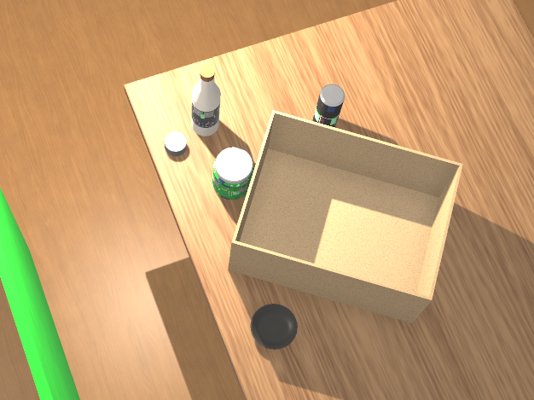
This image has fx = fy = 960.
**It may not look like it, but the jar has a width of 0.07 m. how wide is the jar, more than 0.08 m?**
No.

